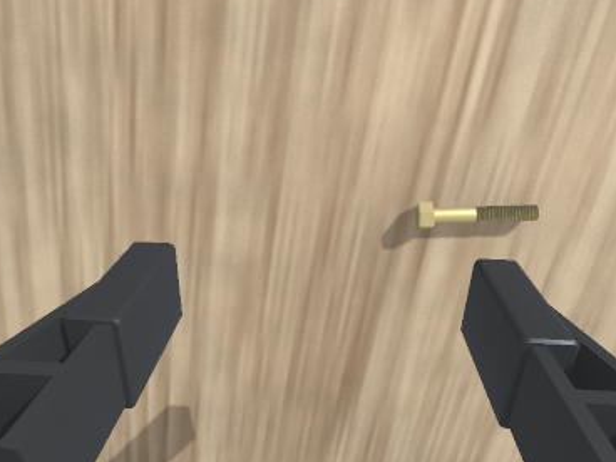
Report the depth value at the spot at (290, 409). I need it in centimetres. 21cm
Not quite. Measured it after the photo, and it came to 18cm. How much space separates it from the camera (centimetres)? 18cm
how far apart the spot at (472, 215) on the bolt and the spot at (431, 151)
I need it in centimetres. 2.4cm
